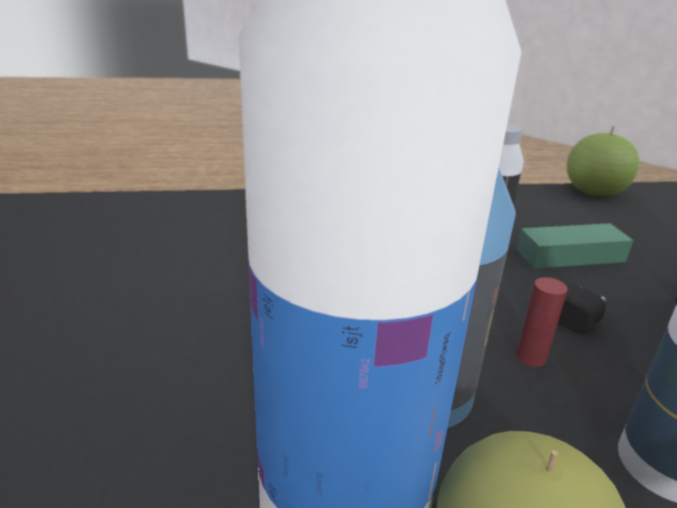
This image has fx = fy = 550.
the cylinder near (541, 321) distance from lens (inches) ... 14.8
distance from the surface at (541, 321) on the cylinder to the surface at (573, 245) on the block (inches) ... 6.6
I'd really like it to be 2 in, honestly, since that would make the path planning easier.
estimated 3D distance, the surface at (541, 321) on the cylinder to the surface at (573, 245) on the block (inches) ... 6.6
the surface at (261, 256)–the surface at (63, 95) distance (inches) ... 168.4
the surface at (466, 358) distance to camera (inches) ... 12.4
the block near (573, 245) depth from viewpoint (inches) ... 20.1
